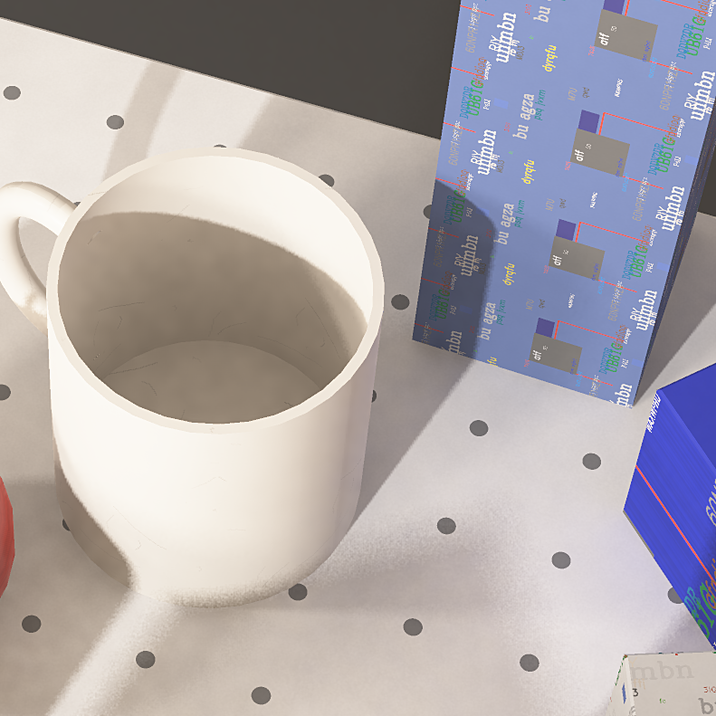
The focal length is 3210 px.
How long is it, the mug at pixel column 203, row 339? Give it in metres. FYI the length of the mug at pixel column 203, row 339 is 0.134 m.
0.134 m
